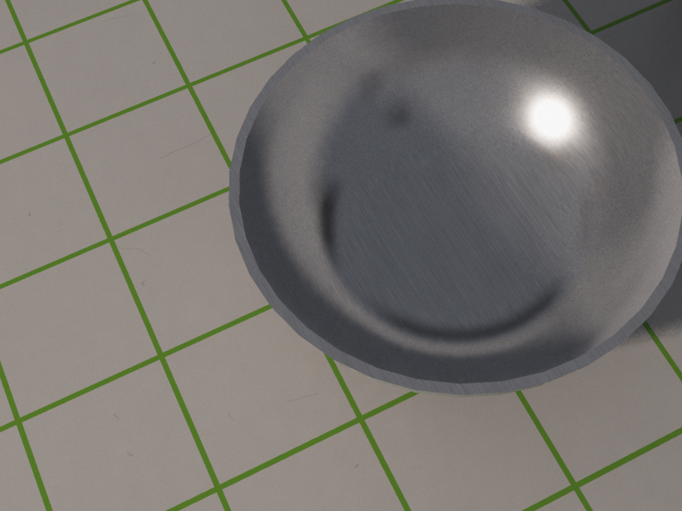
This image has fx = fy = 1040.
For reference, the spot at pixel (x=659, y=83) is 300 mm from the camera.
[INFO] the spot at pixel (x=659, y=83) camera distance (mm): 300
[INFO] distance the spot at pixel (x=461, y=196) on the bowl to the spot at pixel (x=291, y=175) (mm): 47
